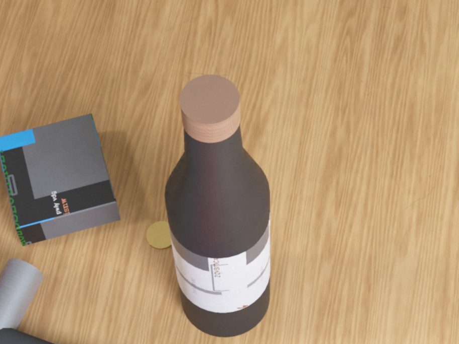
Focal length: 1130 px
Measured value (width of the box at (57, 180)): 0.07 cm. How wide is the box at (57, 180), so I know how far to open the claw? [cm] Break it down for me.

0.07 cm can't be right, so I'll go by the picture.
Depth ≈ 78.3 cm
Endpoints: (7, 192), (106, 166)
Span in pixels = √((106 - 7)² + (192 - 166)²) = 102 px
Physical span = depth · span in pixels / focal length = 78.3 · 102 / 1130 = 7.1 cm
